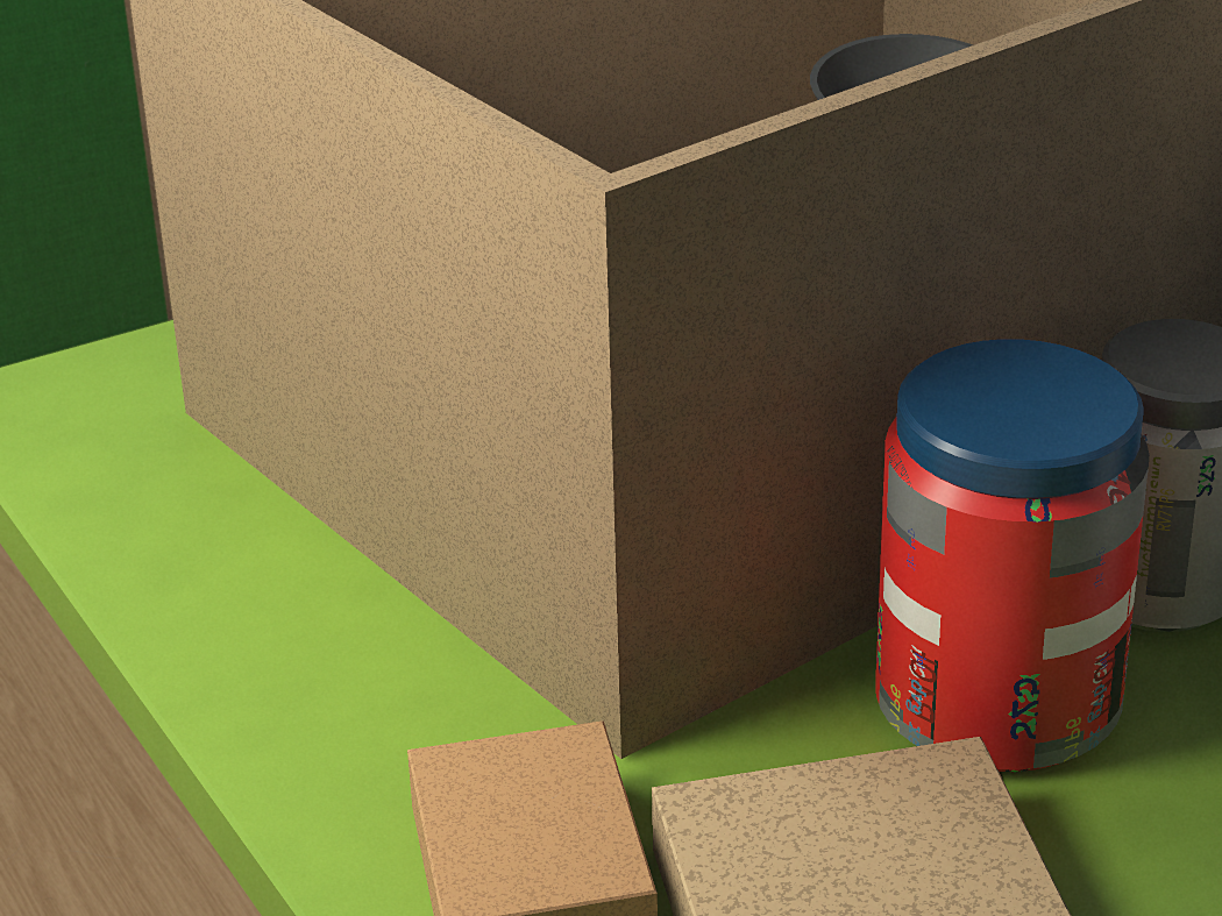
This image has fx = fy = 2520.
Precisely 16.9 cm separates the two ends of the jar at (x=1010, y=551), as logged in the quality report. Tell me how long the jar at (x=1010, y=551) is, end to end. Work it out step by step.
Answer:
Actual size = 16.9 cm (your figure)
So the length is 16.9 cm.
